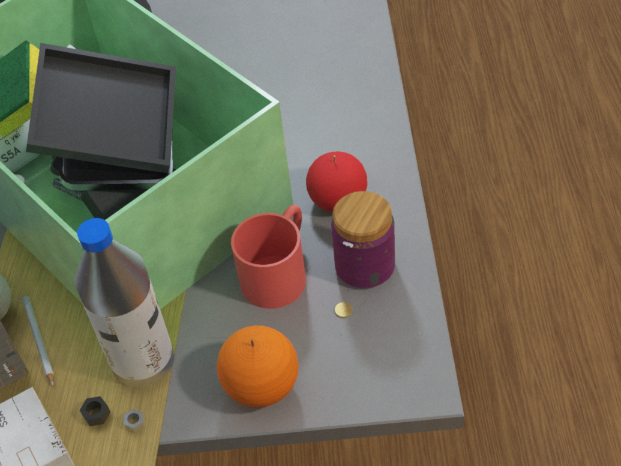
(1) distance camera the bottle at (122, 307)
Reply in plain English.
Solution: The camera is 38.1 inches from the bottle at (122, 307).
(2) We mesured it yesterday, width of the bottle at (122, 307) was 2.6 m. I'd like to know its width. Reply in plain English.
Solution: I think there's been a mix-up: it looks like 2.6 inches, not 2.6 m.
